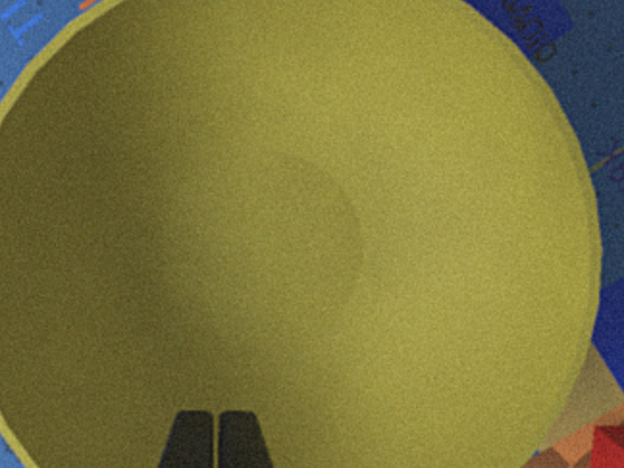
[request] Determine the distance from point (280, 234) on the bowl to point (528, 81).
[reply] 99 mm
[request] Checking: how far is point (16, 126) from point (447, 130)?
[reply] 136 mm
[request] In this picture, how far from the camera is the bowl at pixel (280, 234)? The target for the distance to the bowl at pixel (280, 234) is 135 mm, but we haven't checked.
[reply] 266 mm
